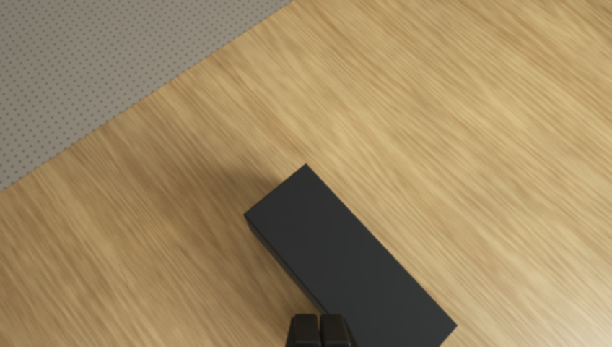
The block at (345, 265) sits 16.1 cm from the camera.
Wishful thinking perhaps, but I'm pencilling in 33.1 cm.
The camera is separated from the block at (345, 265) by 16.1 cm.
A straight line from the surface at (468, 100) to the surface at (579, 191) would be 8.9 cm long.
